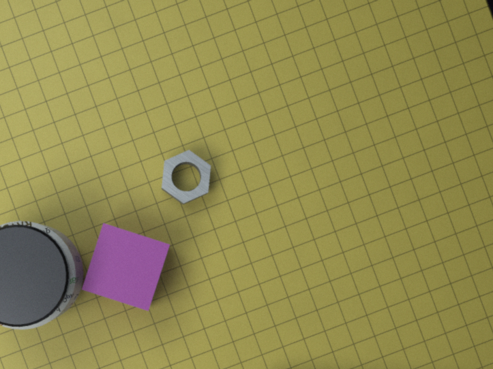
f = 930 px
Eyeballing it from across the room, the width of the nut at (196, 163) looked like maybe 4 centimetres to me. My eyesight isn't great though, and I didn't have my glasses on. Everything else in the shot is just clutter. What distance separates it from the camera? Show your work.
True size: about 4.4 cm
Endpoints: (161, 188), (210, 166)
Size in the image = sqrt((210 - 161)^2 + (188 - 166)^2) = 54 px
Depth = focal length * true size / size in the image = 930 * 4.4 / 54 = 75.8 cm
